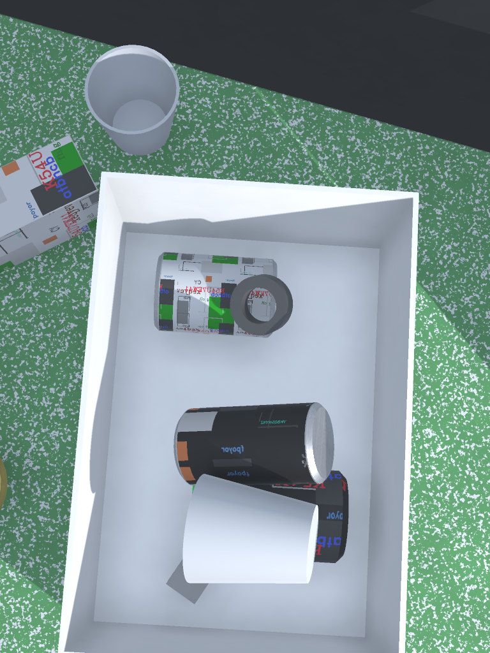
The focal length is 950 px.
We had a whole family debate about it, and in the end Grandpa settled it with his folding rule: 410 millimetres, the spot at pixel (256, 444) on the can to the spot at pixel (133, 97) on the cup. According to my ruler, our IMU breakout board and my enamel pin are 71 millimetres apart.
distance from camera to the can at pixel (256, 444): 786 millimetres
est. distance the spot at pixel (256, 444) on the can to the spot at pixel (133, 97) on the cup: 410 millimetres
